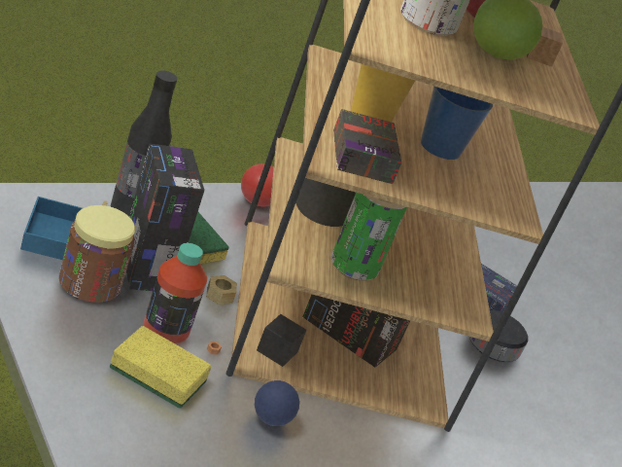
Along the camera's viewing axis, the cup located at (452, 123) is 4.7 ft out.
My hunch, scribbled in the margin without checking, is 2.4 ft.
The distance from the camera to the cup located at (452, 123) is 4.7 ft.
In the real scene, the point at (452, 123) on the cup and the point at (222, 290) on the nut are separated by 1.3 ft, point to point.
